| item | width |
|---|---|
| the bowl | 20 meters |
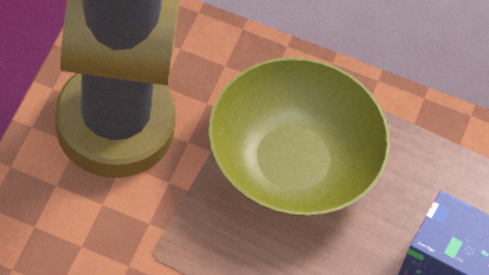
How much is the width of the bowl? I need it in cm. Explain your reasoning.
20 meters can't be right, so I'll go by the picture.
Depth: about 163.0 cm
Edges: (210, 136), (388, 136)
Apparent size = 388 - 210 = 178 px
Focal length: about 1680 px
Physical size = depth * apparent size / focal length = 163.0 * 178 / 1680 = 17.3 cm
